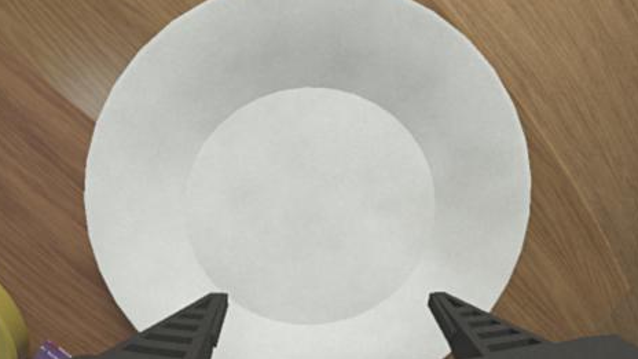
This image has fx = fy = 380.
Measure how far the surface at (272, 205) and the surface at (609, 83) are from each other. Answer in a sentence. A straight line from the surface at (272, 205) to the surface at (609, 83) would be 1.118 m long.
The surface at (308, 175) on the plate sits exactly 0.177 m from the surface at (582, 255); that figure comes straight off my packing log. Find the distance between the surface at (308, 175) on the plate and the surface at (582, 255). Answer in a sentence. The straight-line distance between the surface at (308, 175) on the plate and the surface at (582, 255) is 0.177 m.
